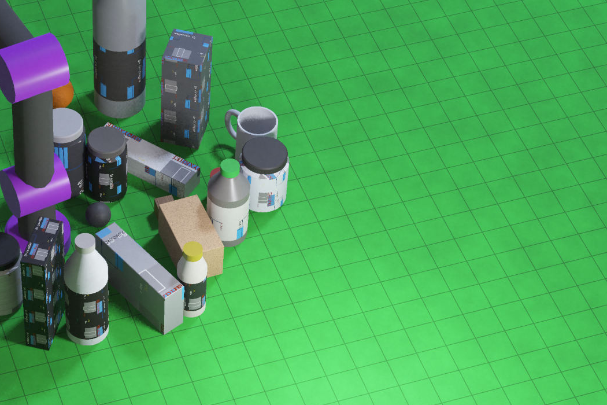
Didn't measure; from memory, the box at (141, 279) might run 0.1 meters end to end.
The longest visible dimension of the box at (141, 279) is 0.19 meters.
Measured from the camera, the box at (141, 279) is 2.92 meters away.
